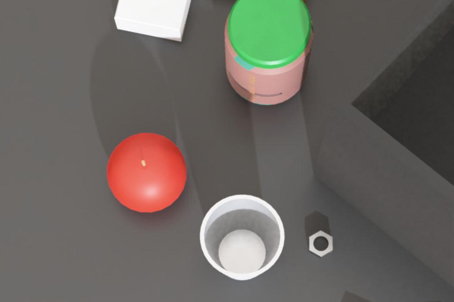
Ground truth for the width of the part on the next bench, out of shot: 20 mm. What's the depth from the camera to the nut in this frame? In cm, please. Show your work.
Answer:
Actual size: about 2.2 cm
Edge pixels: (309, 238), (332, 250)
Size in pixels = sqrt((332 - 309)^2 + (250 - 238)^2) = 26 px
Focal length: about 1240 px
Distance from the camera = focal length * actual size / size in pixels = 1240 * 2.2 / 26 = 104.9 cm
